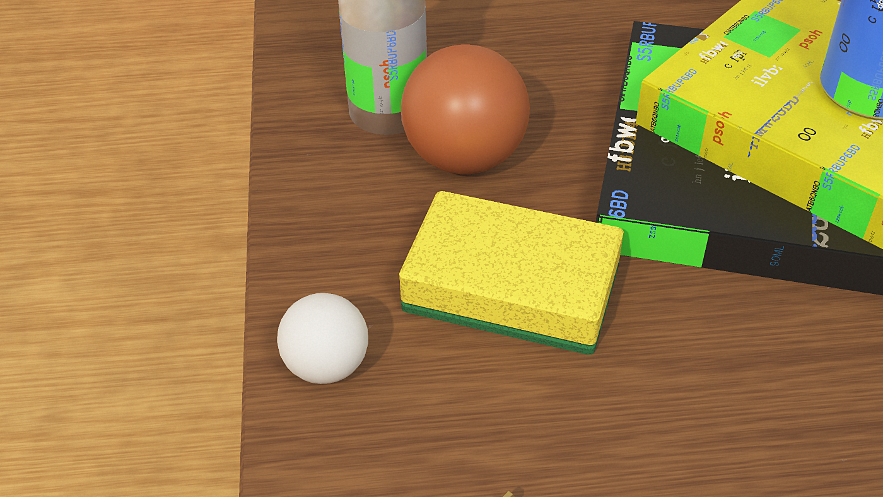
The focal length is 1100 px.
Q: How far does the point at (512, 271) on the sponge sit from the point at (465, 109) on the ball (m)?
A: ~0.089 m
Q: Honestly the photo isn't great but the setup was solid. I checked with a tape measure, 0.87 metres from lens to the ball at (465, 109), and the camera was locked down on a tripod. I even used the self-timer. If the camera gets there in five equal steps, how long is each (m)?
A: 0.174 m
